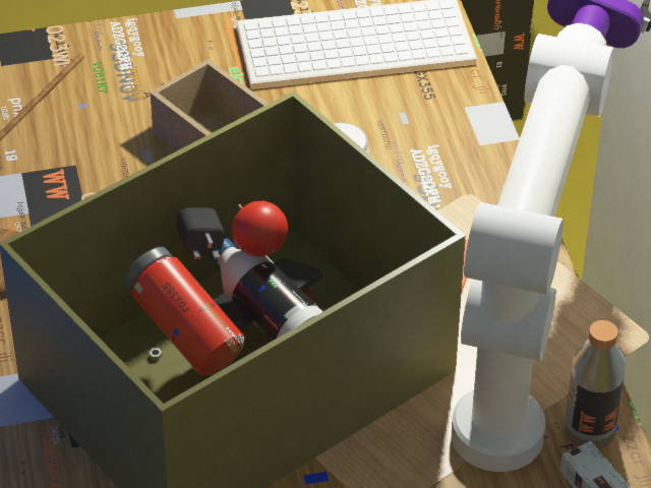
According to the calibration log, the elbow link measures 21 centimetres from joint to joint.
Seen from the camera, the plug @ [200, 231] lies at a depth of 240 centimetres.
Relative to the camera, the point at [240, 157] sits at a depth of 250 centimetres.
